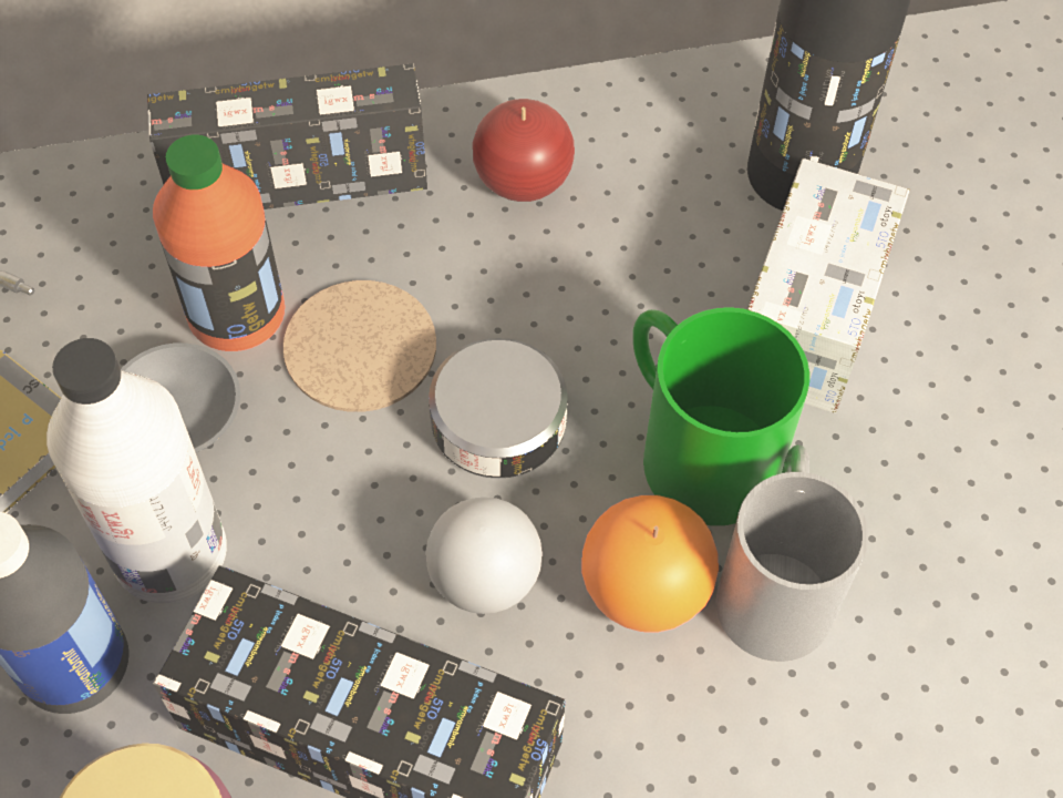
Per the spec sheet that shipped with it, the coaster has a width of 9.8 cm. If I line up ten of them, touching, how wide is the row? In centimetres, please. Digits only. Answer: 98
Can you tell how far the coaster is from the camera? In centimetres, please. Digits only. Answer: 98.9
